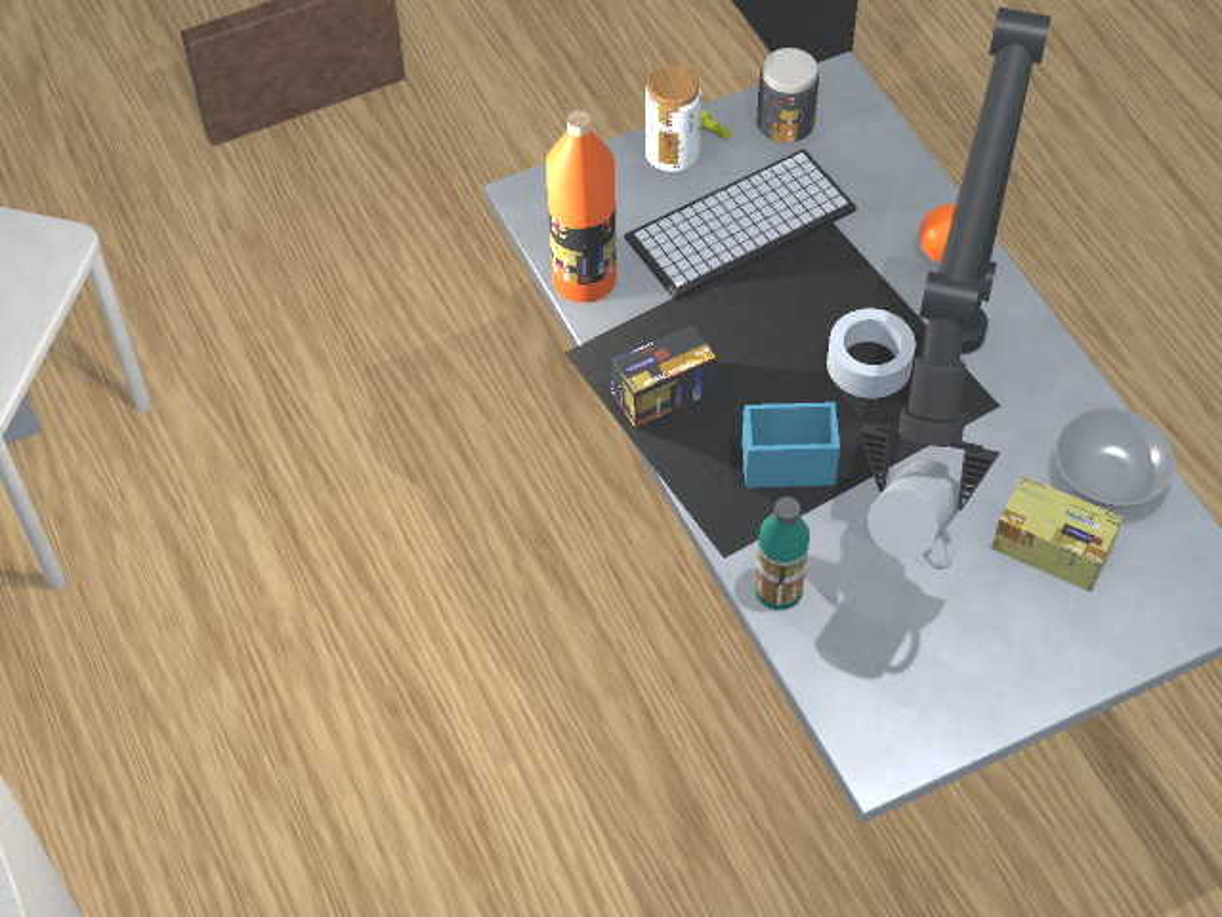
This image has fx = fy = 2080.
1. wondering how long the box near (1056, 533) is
0.13 meters
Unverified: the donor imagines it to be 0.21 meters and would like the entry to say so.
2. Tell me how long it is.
0.13 meters
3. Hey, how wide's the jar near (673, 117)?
0.07 meters
